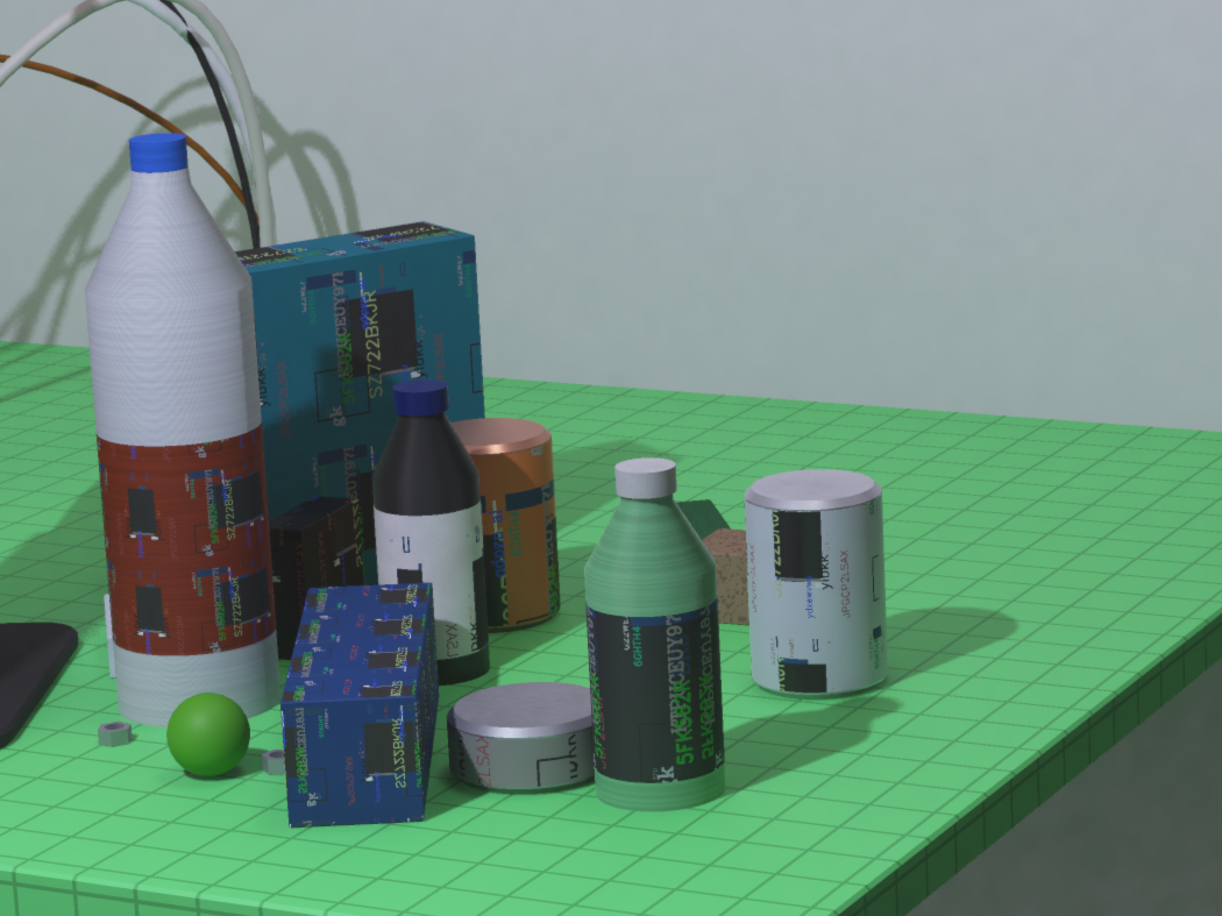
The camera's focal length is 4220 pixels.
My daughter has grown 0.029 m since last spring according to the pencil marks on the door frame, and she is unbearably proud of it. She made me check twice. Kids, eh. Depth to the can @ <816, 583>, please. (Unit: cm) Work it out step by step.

True size ≈ 12.4 cm
Endpoints: (811, 469), (821, 698)
Size in the image = √((821 − 811)² + (698 − 469)²) = 229 px
Distance from the camera = focal length × true size / size in the image = 4220 × 12.4 / 229 = 228.5 cm
